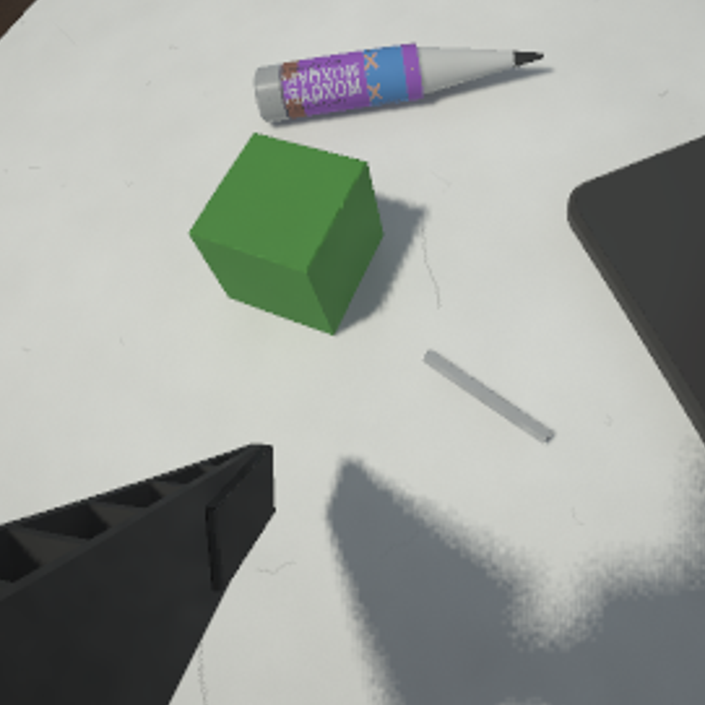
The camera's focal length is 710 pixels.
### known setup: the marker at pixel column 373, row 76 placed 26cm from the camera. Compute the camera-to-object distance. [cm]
26 cm.

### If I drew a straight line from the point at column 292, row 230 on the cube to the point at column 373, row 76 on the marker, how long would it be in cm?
9.2 cm.

